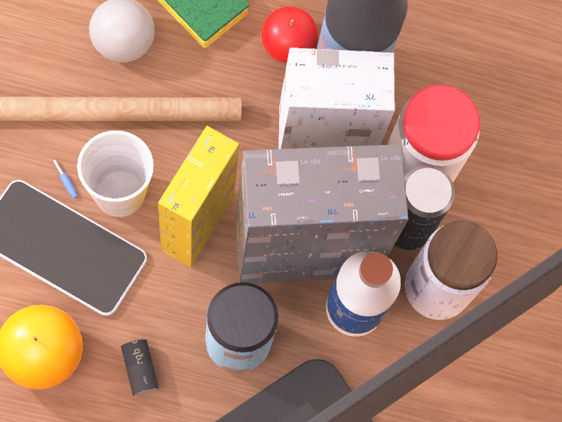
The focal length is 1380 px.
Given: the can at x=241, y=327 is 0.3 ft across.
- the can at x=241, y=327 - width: 0.3 ft.
